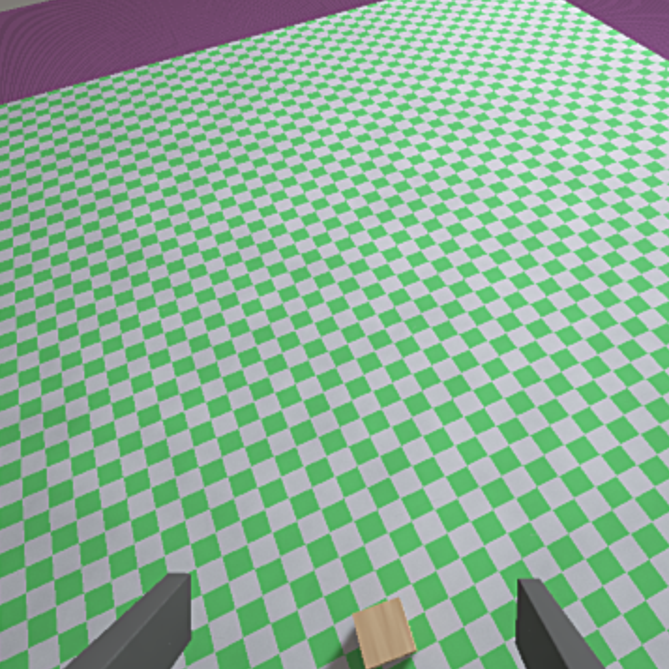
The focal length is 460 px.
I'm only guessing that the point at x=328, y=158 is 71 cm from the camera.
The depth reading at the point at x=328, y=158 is 51.6 cm.
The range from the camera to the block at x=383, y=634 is 21.4 cm.
